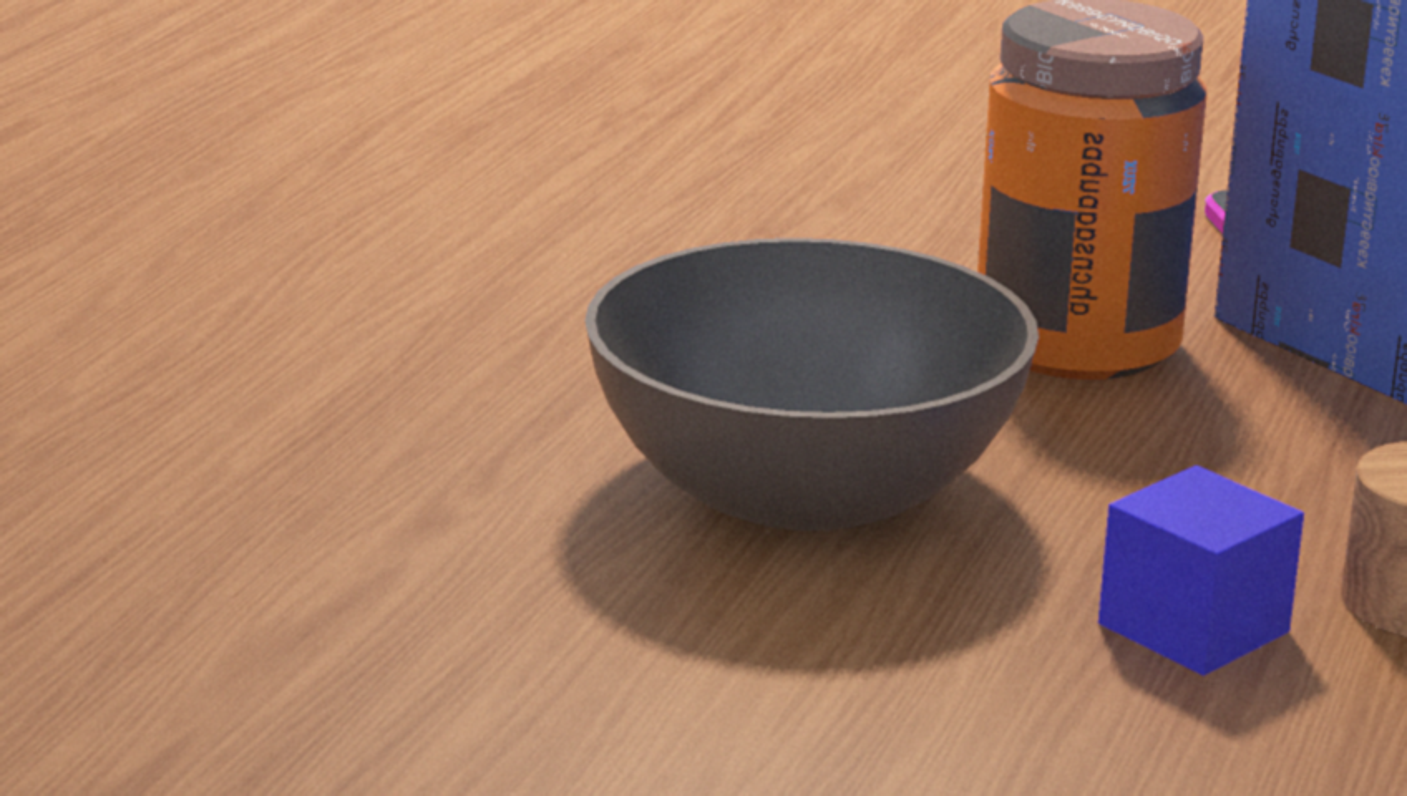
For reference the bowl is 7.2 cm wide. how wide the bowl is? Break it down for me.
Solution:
Actual span ≈ 7.2 cm (given)
Answer: 7.2 cm
